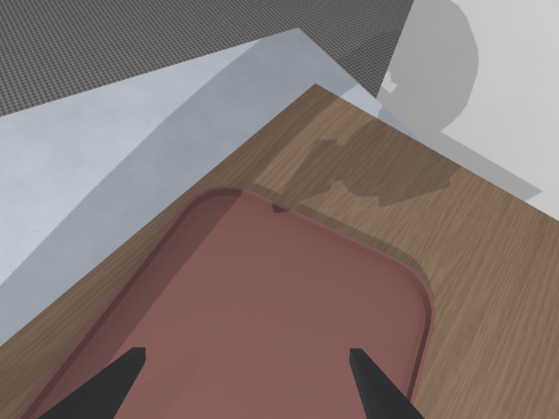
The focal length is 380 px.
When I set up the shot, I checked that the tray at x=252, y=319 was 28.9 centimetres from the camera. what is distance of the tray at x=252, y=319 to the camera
28.9 centimetres.
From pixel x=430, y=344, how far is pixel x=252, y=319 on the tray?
Approx. 14 centimetres.
